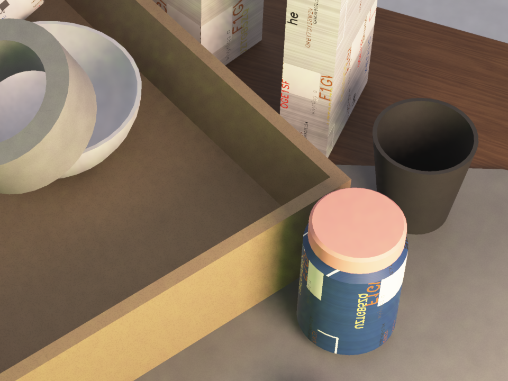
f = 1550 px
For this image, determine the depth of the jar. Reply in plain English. It's about 0.959 m away.
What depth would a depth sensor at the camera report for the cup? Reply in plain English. It's about 1.103 m away.
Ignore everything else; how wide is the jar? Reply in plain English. Approximately 0.065 m.
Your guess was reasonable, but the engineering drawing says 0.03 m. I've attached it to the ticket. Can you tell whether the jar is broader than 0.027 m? yep
